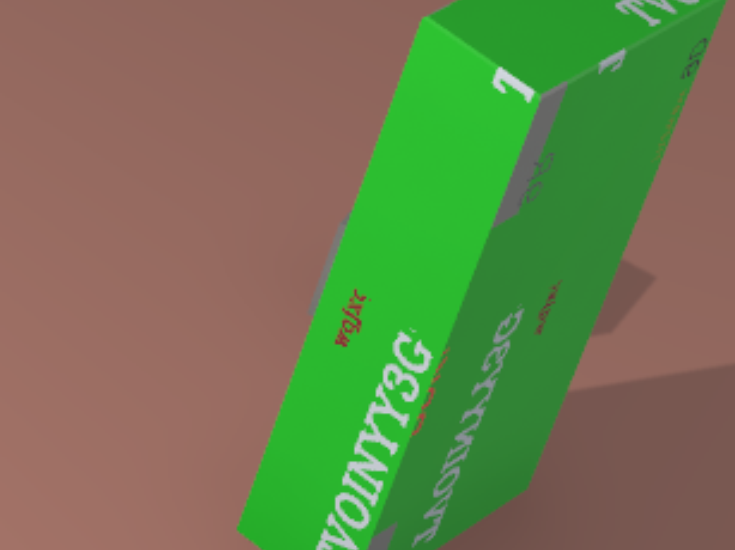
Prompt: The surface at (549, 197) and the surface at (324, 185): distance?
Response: 0.7 ft

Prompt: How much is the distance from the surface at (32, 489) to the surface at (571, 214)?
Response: 0.6 ft

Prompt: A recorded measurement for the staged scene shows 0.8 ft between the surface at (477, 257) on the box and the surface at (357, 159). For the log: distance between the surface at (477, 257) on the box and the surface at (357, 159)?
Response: 0.8 ft

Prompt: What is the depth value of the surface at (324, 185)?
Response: 4.7 ft

